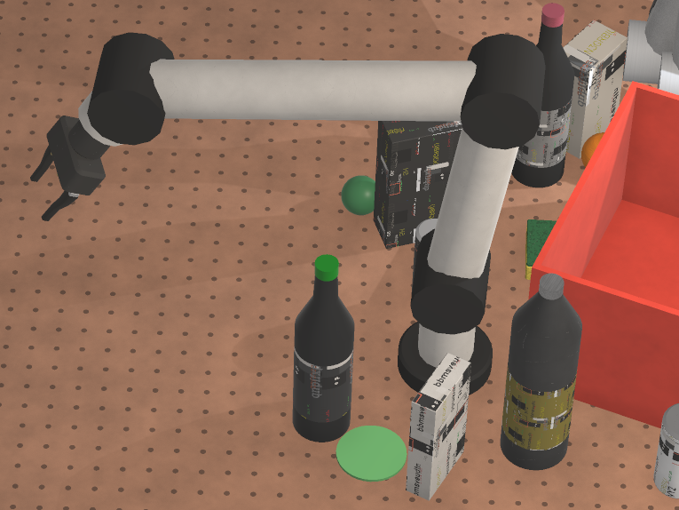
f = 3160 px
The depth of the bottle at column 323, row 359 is 13.1 feet.
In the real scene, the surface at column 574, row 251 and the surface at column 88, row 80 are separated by 2.6 feet, point to point.
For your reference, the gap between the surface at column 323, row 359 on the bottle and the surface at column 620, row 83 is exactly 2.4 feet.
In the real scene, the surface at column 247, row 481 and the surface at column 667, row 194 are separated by 2.5 feet, point to point.
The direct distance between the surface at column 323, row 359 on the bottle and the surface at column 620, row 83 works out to 2.4 feet.
